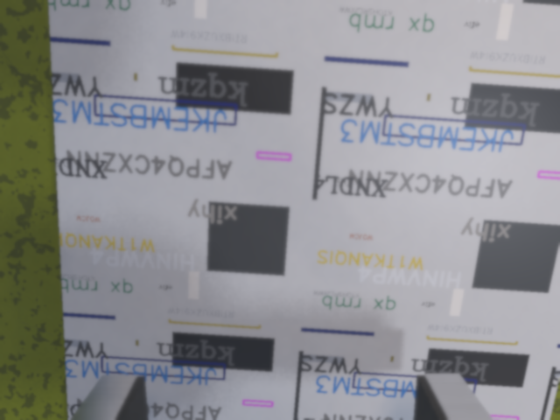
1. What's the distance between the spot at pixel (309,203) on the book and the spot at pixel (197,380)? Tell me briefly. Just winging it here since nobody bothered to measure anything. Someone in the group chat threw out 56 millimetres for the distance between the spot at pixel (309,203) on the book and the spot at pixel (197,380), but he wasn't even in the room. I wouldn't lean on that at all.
Roughly 65 millimetres in a straight line.
